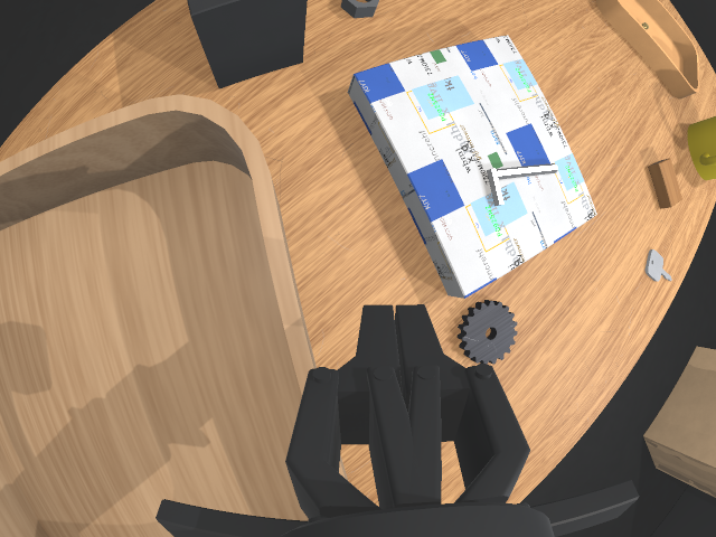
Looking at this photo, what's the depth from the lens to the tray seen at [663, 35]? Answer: The depth is 292 millimeters.
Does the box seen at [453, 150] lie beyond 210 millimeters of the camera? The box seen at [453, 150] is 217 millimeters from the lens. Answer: Yes.
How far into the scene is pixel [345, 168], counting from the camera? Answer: The depth is 234 millimeters.
